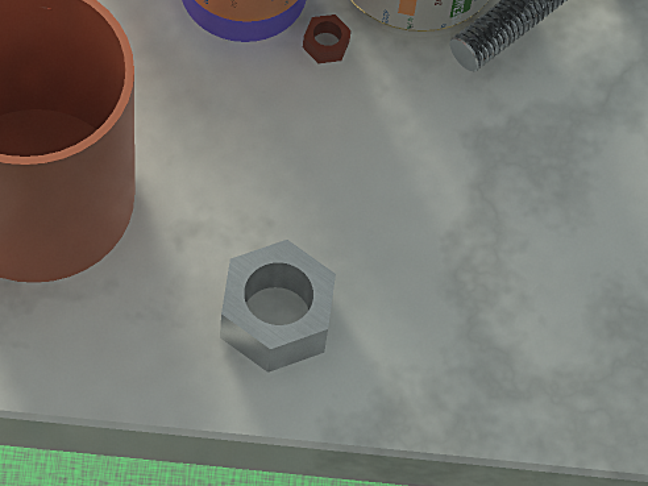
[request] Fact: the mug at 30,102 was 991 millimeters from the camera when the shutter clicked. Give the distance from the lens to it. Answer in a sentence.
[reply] It's 991 millimeters away.
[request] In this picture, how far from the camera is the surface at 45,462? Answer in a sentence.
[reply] The camera is 1856 millimeters from the surface at 45,462.
